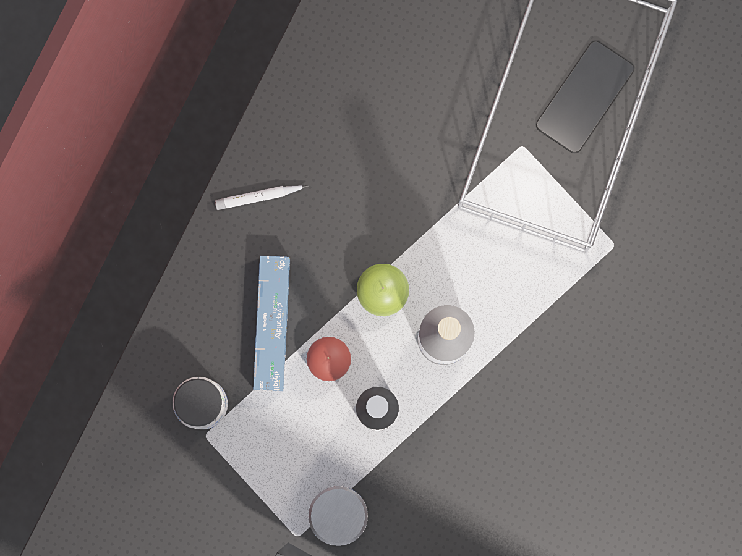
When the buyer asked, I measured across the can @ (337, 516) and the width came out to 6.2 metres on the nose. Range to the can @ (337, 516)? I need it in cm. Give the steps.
6.2 metres can't be right, so I'll go by the picture.
Real size ≈ 8.4 cm
Edge pixels: (308, 516), (367, 516)
Size in pixels = 367 - 308 = 59 px
Focal length ≈ 2500 px
Depth = focal length · real size / size in pixels = 2500 · 8.4 / 59 = 355.9 cm
